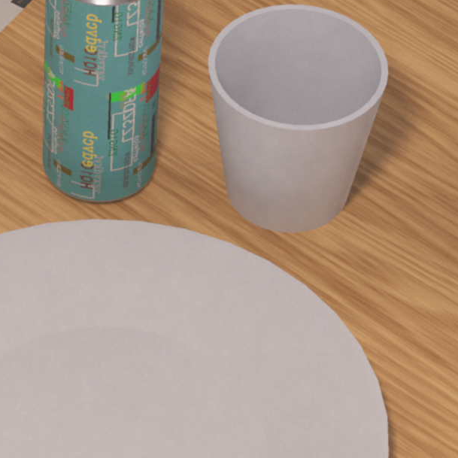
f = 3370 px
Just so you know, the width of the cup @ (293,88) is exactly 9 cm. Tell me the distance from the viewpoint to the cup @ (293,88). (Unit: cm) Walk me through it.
True span: about 9.0 cm (from the question)
Edges: (211, 89), (366, 142)
Span in the image = sqrt((366 - 211)^2 + (142 - 89)^2) = 164 px
Distance from the camera = focal length * true span / span in the image = 3370 * 9.0 / 164 = 184.9 cm
